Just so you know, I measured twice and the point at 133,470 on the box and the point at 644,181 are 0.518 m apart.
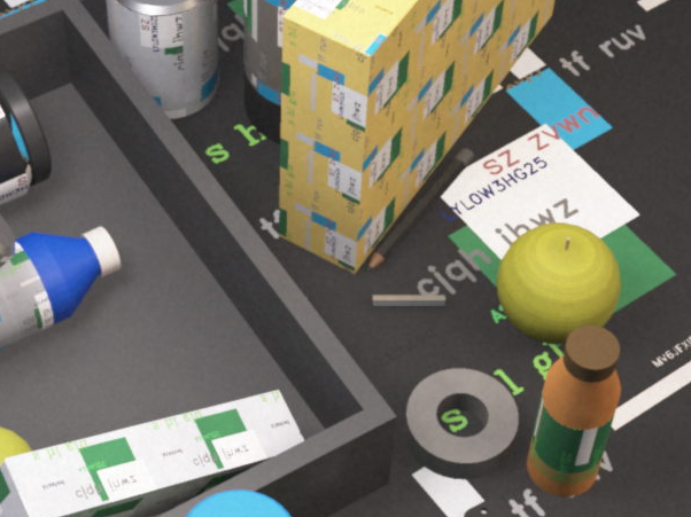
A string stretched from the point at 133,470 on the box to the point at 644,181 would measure 0.518 m.
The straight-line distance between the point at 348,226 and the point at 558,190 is 0.195 m.
